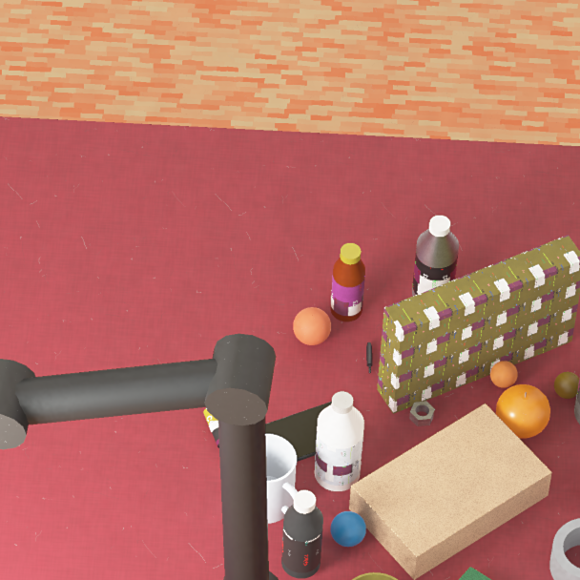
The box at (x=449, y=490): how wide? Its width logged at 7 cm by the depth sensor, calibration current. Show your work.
Actual span ≈ 7.0 cm (given)
There's nothing to calculate: the width is 7.0 cm.
